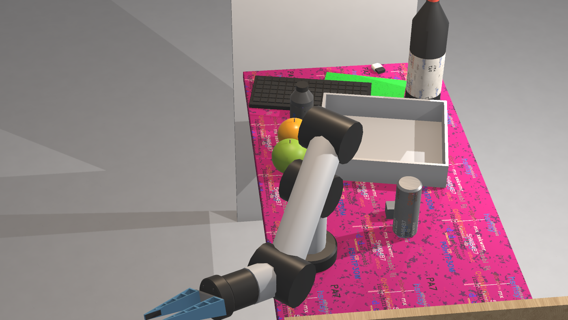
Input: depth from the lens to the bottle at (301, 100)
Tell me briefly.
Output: The camera is 2.49 m from the bottle at (301, 100).
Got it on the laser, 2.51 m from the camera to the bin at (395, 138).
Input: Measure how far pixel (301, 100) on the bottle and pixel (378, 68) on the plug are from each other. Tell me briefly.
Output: I get 0.35 m.
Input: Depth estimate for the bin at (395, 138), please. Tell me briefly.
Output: From what you told me, 2.51 m.
